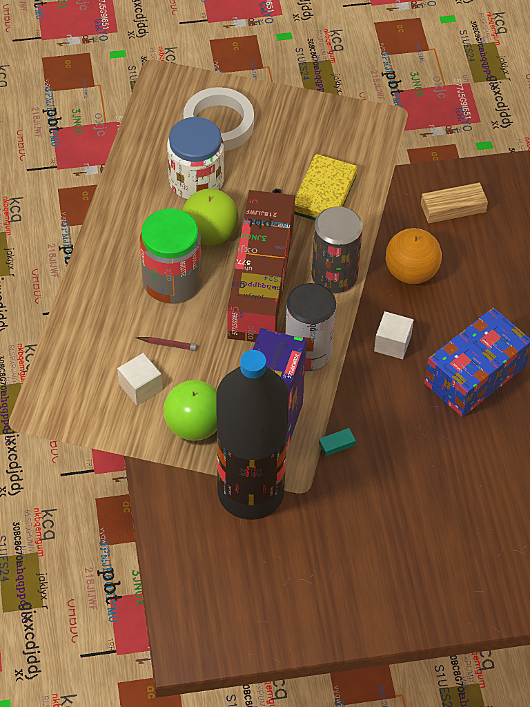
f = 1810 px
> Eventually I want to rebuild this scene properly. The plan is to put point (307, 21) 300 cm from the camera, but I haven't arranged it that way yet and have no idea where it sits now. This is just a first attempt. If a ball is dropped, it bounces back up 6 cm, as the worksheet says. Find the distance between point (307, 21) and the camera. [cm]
The depth is 380 cm.
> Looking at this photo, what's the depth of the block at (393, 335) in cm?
Depth: 248 cm.
